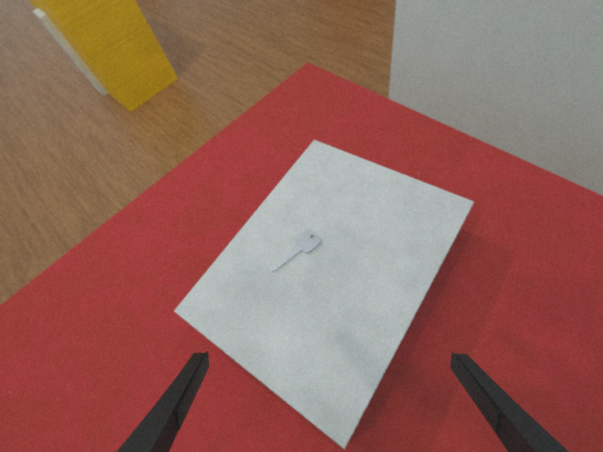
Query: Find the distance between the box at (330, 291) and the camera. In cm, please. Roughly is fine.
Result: Approx. 28cm.
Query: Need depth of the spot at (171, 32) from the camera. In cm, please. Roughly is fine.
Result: Approx. 188cm.
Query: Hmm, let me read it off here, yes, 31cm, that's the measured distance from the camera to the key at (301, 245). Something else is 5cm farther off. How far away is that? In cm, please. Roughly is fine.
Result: 36cm.
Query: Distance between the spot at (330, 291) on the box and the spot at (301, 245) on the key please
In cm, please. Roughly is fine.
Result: Approx. 5cm.
